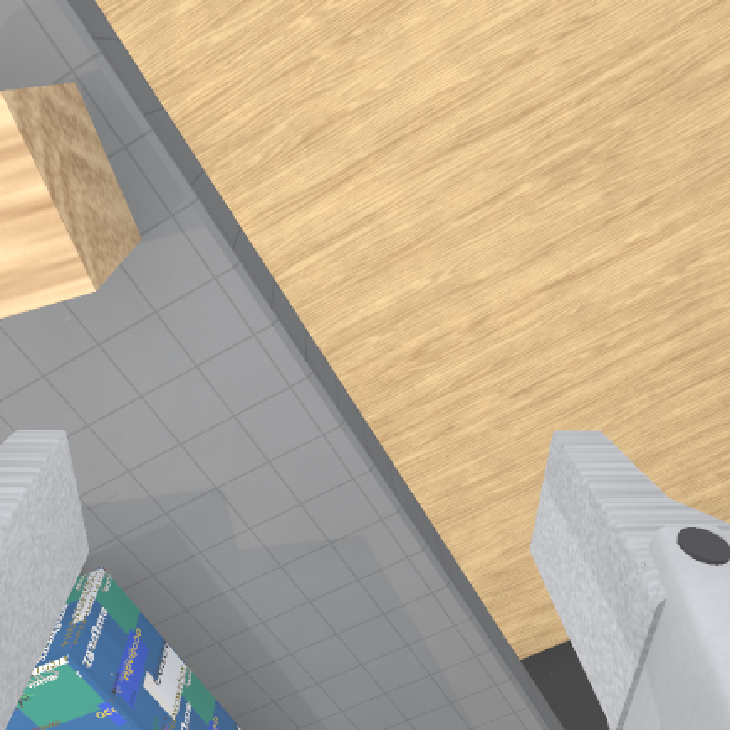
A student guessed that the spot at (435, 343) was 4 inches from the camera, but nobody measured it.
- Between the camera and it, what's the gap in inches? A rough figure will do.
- 46 inches
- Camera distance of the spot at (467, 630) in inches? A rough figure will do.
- 10 inches
